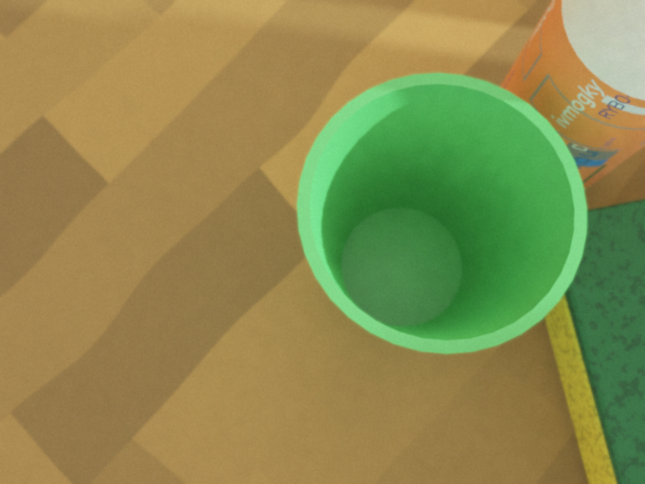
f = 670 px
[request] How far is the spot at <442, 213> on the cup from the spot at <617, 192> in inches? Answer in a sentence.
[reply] Measured point to point, the spot at <442, 213> on the cup and the spot at <617, 192> are 2.7 inches apart.
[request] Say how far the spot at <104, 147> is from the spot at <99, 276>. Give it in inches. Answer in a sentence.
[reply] As the crow flies, the spot at <104, 147> to the spot at <99, 276> is 1.9 inches.
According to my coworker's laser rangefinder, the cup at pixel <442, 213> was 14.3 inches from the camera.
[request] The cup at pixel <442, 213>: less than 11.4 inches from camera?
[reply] No.
